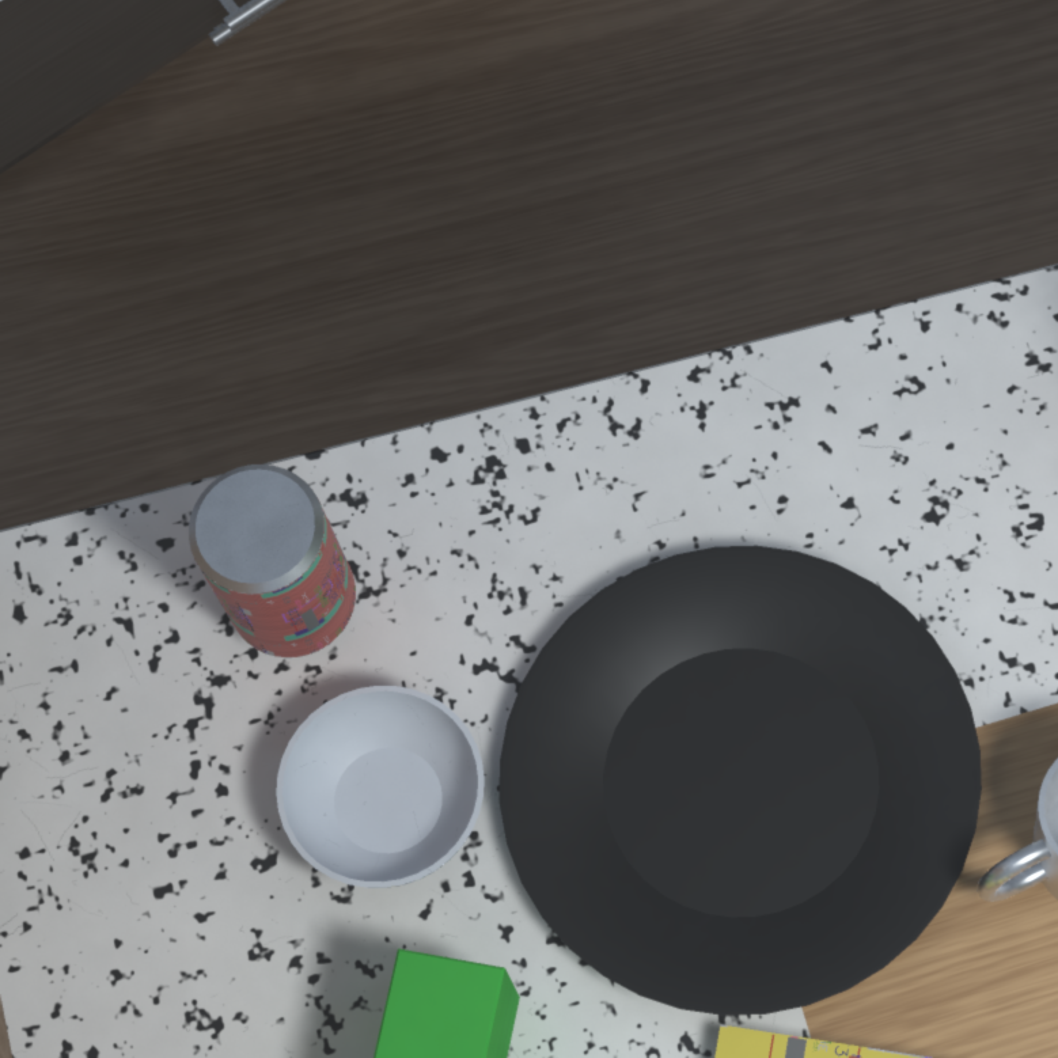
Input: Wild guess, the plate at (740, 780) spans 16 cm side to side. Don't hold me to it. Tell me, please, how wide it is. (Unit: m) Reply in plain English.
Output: Maybe 0.24 m.
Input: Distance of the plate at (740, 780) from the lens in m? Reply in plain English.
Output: It's about 1.92 m away.
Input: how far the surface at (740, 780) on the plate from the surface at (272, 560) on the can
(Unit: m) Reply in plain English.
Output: roughly 0.26 m
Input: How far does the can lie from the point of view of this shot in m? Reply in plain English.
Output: I'd estimate 1.83 m.
